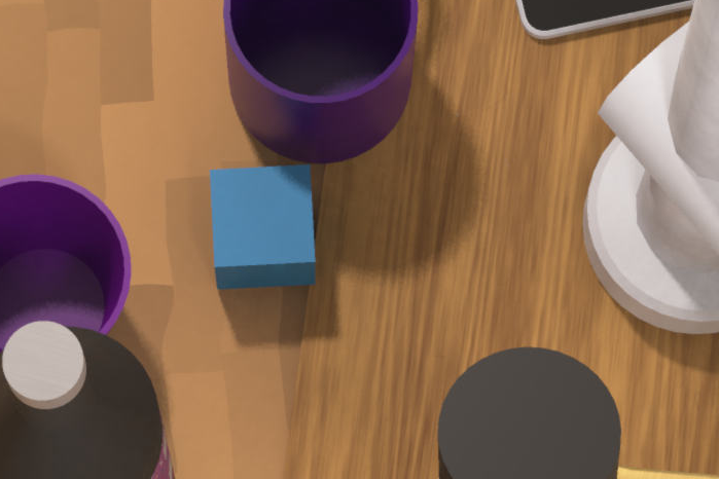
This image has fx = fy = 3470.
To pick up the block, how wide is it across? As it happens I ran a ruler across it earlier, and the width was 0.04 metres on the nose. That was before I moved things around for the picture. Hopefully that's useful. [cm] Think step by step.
Real size ≈ 4.0 cm (given)
So the width is 4.0 cm.
